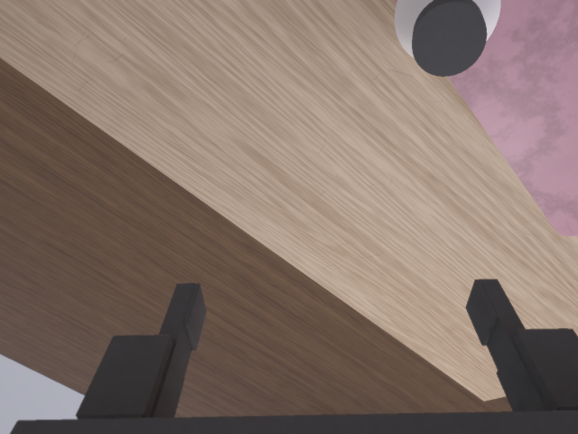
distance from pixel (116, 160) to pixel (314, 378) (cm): 168
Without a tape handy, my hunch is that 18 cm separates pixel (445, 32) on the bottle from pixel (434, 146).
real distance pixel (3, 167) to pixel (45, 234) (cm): 42
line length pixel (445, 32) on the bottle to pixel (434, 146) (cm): 19
